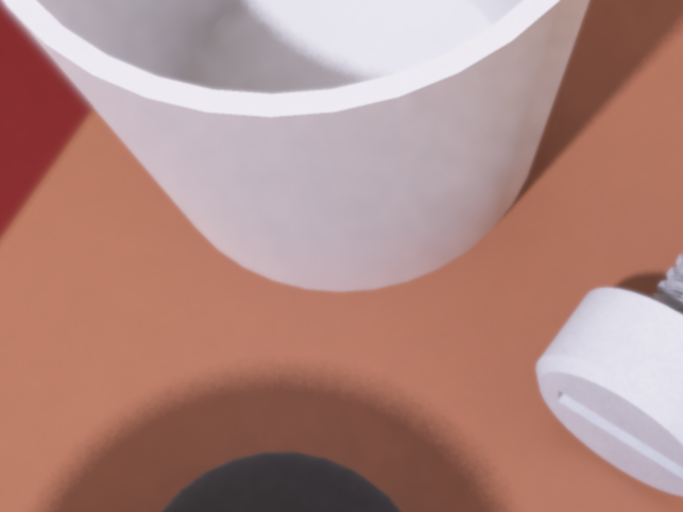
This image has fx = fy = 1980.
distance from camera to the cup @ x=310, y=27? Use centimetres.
31.8 centimeters
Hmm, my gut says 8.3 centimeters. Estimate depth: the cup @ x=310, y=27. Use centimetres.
31.8 centimeters
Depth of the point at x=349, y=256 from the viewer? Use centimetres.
28.3 centimeters
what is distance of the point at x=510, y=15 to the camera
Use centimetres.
23 centimeters
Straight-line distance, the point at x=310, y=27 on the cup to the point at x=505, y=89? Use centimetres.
7.9 centimeters
